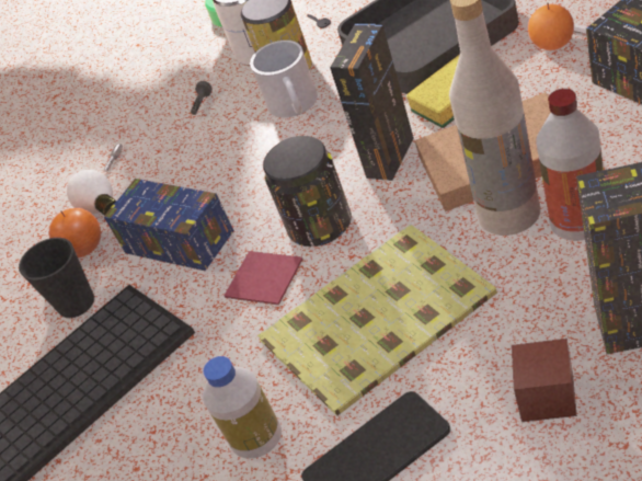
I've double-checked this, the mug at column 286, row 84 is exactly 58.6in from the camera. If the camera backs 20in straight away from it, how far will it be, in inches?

That comes to 78.6in.

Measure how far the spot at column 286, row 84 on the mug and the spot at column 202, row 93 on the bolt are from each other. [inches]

The segment joining the spot at column 286, row 84 on the mug and the spot at column 202, row 93 on the bolt has a length of 7in.

